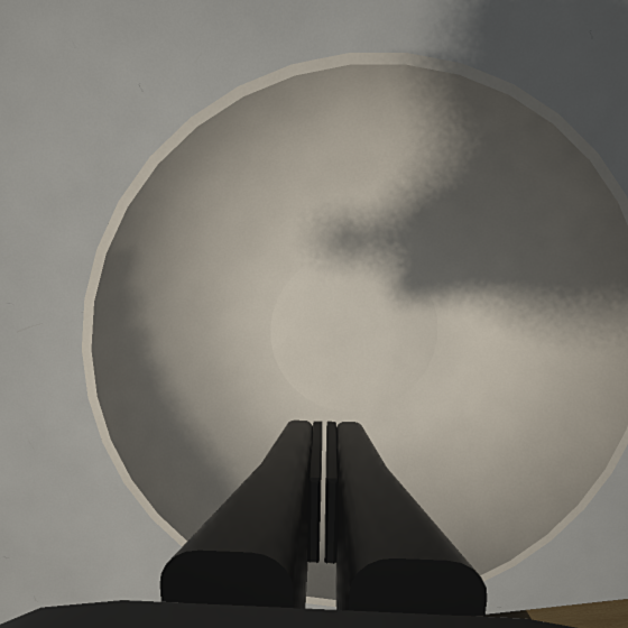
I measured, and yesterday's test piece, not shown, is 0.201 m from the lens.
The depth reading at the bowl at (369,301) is 0.17 m.
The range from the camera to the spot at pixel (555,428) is 0.152 m.
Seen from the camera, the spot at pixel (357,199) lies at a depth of 0.157 m.
